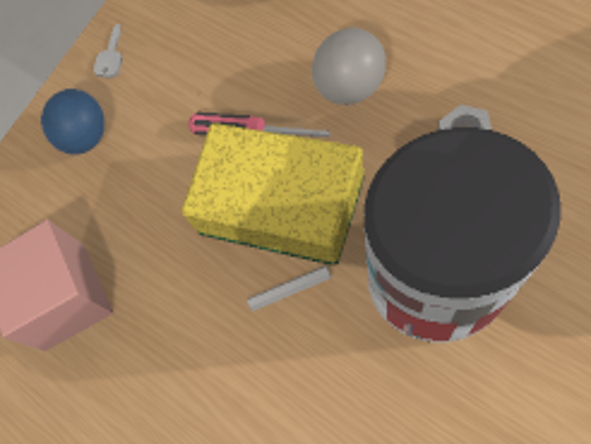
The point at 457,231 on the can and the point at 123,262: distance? 0.222 m
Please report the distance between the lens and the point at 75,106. Maybe 0.404 m.
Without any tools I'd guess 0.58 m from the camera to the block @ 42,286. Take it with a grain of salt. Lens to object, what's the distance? It's 0.348 m away.
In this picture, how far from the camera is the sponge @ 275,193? Roughly 0.364 m from the viewpoint.
